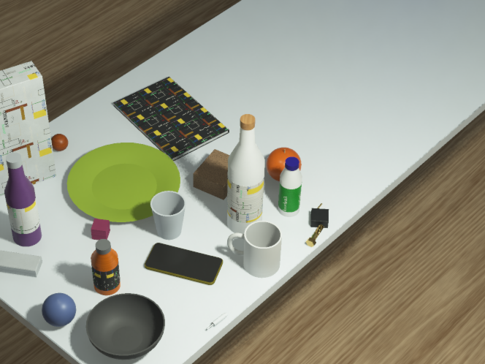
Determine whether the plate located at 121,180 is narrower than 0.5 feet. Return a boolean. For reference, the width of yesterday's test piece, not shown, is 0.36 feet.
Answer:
False
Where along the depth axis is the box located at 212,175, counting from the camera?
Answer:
Depth: 8.1 feet.
